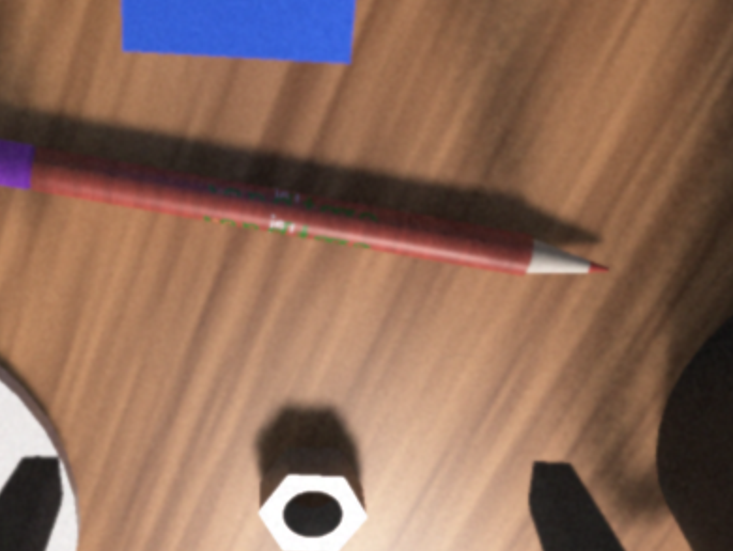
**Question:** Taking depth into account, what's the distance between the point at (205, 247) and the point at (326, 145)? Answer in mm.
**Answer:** About 30mm.

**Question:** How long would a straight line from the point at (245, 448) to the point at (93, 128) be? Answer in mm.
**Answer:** About 74mm.

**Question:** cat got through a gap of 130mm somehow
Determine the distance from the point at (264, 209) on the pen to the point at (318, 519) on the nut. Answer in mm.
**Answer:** About 73mm.

